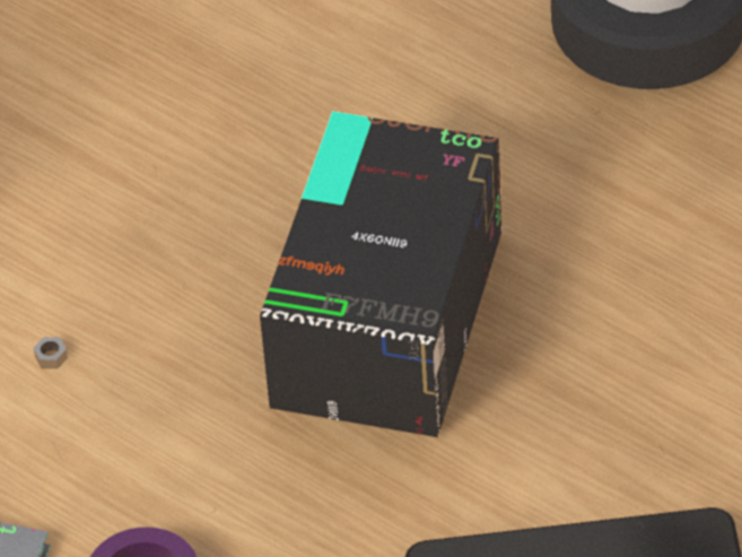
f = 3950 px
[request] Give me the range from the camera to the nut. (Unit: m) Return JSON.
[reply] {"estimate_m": 1.76}
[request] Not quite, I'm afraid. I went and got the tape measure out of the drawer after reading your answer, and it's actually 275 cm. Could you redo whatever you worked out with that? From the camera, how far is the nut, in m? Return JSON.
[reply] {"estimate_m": 2.75}
